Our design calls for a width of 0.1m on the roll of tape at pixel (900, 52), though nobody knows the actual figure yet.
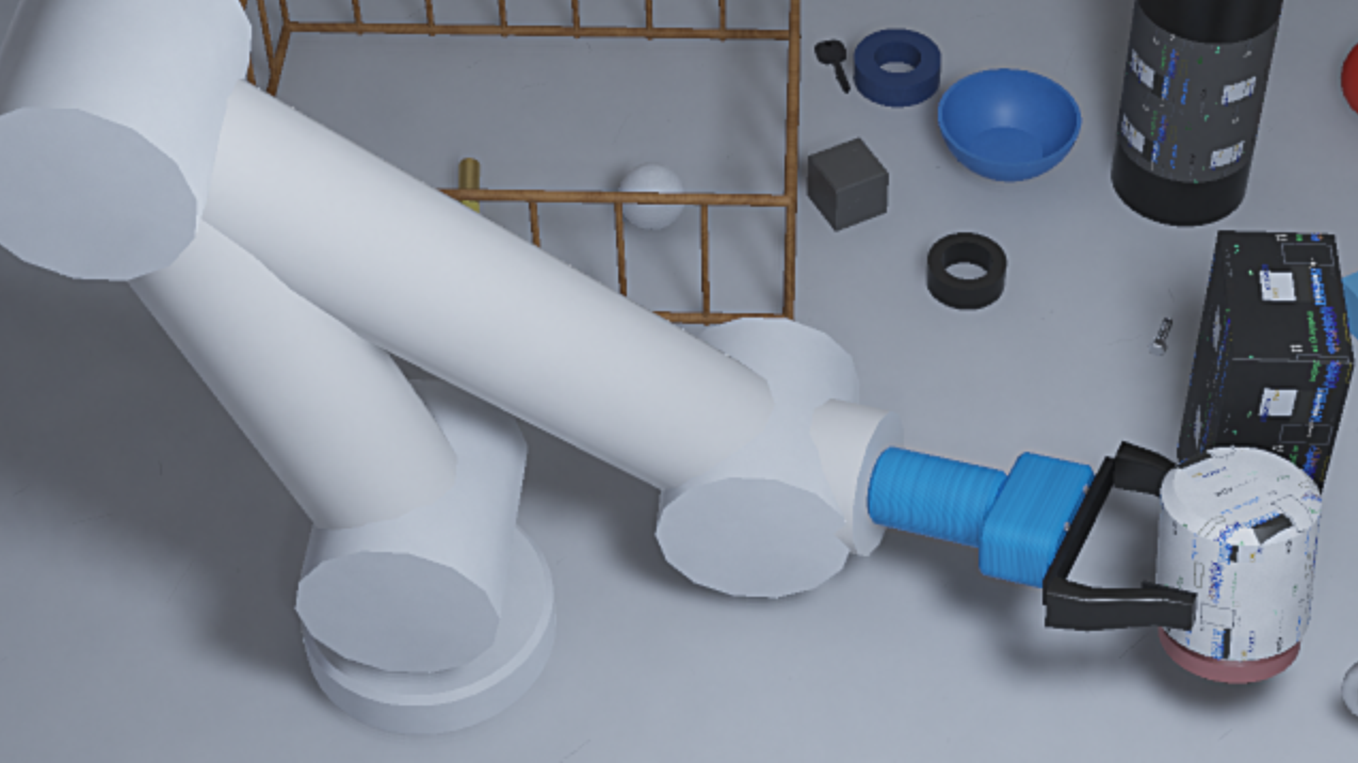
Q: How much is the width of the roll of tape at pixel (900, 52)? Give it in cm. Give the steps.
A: Depth ≈ 168.0 cm
Edge pixels: (853, 67), (939, 67)
Apparent span = 939 - 853 = 86 px
Focal length ≈ 2490 px
True span = depth · apparent span / focal length = 168.0 · 86 / 2490 = 5.8 cm
